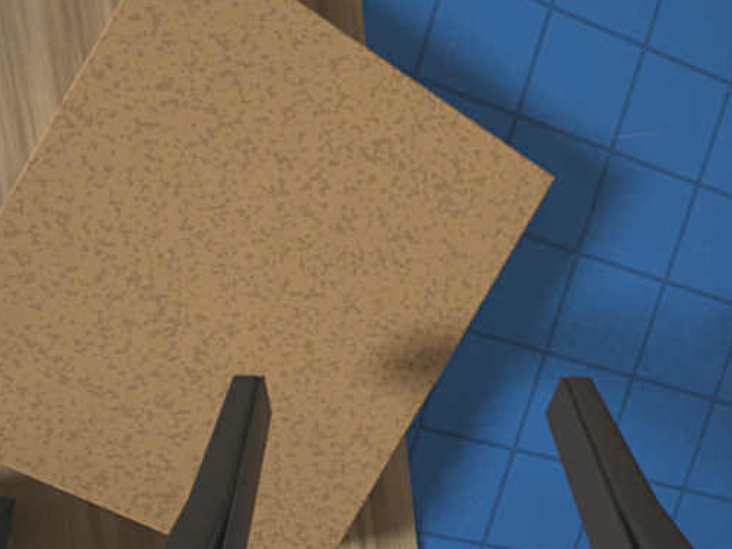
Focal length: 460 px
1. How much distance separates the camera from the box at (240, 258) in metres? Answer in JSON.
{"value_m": 0.122}
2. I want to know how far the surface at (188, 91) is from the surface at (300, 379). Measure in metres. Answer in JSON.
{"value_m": 0.08}
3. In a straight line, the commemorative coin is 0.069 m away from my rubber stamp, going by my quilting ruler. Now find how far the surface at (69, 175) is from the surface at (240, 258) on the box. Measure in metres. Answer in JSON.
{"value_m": 0.045}
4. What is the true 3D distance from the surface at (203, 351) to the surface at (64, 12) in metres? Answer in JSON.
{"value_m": 0.101}
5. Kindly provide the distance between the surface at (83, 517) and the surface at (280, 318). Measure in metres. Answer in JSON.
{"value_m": 0.091}
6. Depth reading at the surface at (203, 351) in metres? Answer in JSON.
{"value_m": 0.123}
